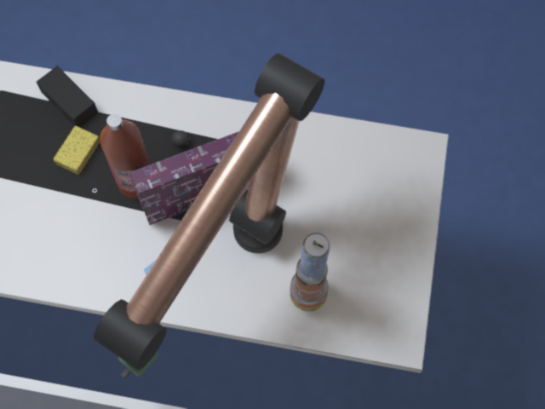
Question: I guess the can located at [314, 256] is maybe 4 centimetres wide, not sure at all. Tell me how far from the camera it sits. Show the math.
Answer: Physical size ≈ 5.1 cm
Opposite edges: (301, 253), (327, 258)
Size in the image = √((327 - 301)² + (258 - 253)²) = 26 px
Focal length ≈ 810 px
Distance from the camera = focal length · physical size / size in the image = 810 · 5.1 / 26 = 158.9 cm
